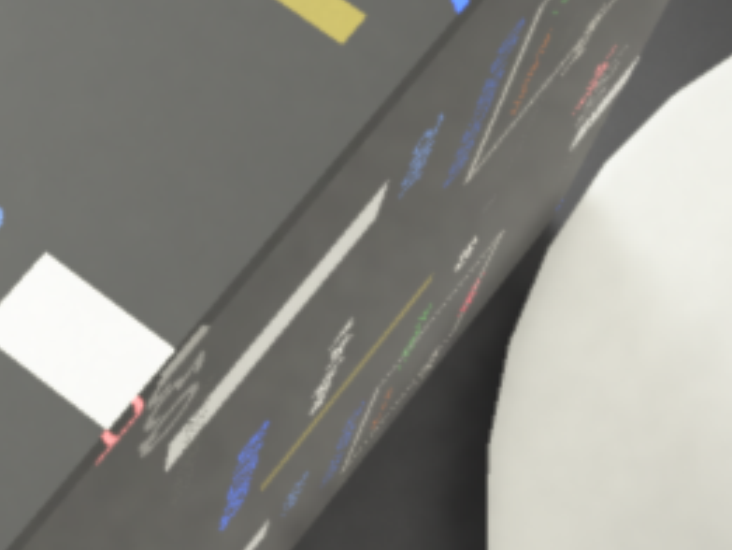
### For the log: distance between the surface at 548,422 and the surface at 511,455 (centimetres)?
~1 cm

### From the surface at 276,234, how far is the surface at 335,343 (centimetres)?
~7.4 cm

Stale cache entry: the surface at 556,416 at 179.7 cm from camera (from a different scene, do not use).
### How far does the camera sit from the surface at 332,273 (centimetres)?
~21.9 cm

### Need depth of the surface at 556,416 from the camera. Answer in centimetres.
~38.1 cm

